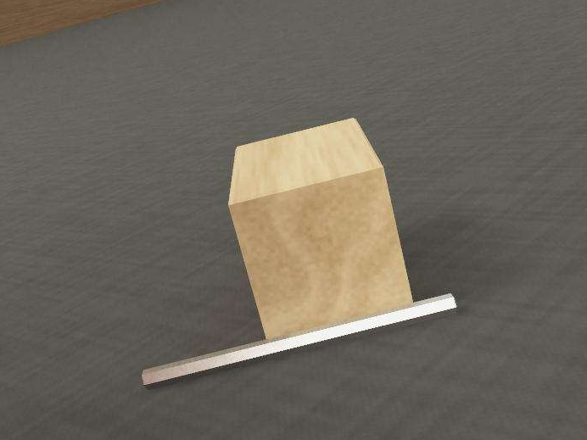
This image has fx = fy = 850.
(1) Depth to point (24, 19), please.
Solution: 353.8 cm
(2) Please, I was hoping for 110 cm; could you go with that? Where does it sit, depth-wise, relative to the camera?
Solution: 353.8 cm
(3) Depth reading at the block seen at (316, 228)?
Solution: 21.3 cm
